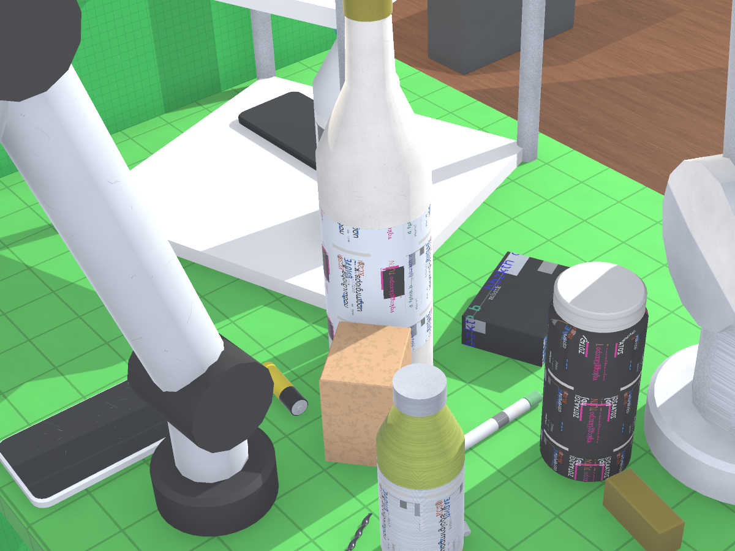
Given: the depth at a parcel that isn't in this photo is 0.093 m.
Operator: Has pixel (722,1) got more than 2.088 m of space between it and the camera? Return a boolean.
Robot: True
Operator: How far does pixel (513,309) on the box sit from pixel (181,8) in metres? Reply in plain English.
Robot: The direct distance between pixel (513,309) on the box and pixel (181,8) works out to 0.492 m.
